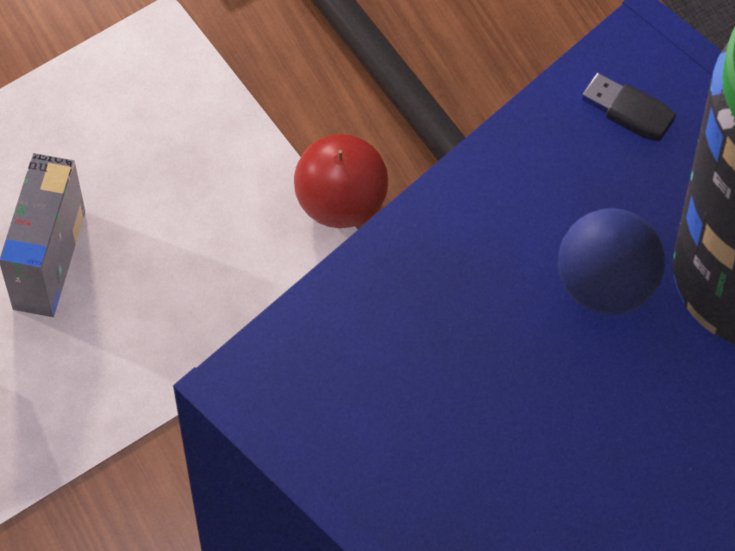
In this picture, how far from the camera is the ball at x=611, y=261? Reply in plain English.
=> Seen from the camera, the ball at x=611, y=261 lies at a depth of 0.918 meters.
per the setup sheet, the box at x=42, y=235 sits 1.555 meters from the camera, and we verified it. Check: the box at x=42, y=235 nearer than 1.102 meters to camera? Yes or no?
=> No.
